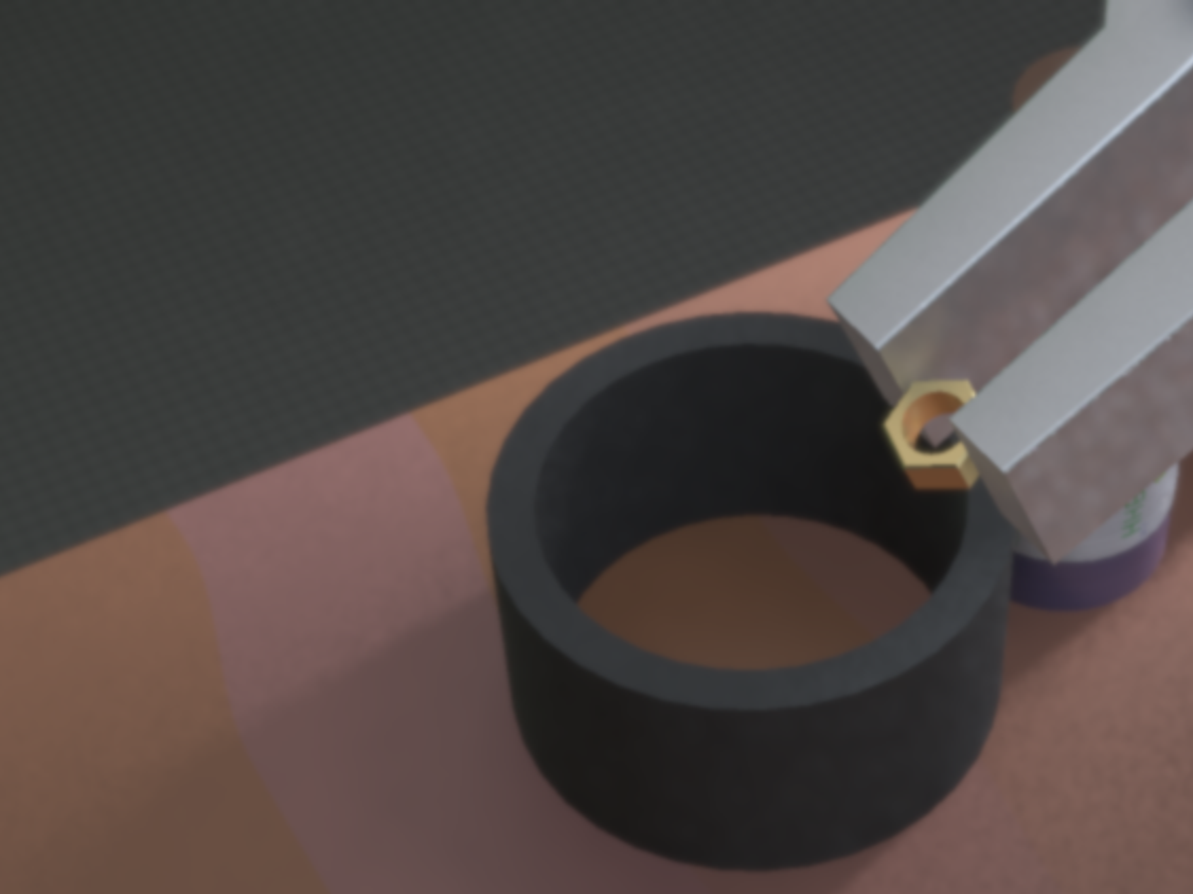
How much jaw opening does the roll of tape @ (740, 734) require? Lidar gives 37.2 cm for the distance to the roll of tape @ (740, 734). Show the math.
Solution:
Depth ≈ 37.2 cm (your figure)
Edges: (500, 628), (1012, 553)
Apparent size = √((1012 − 500)² + (628 − 553)²) = 517 px
Focal length ≈ 2740 px
True size = depth × apparent size ÷ focal length = 37.2 × 517 ÷ 2740 = 7.0 cm
